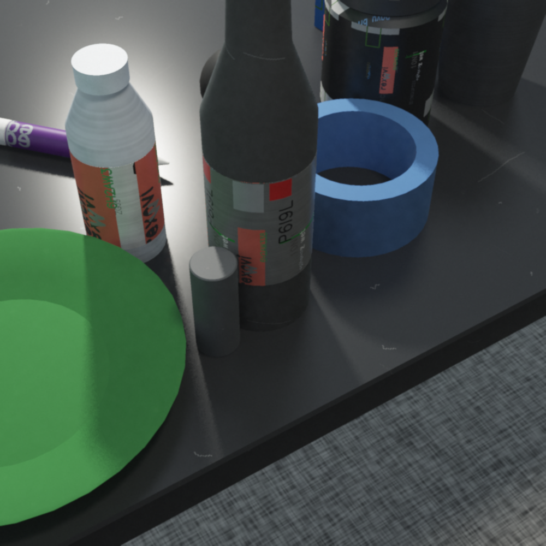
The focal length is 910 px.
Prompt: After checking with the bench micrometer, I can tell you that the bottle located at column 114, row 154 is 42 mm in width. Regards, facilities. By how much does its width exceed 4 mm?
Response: 38 mm

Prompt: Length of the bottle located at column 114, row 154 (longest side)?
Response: roughly 109 mm

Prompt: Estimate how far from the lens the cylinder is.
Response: roughly 419 mm

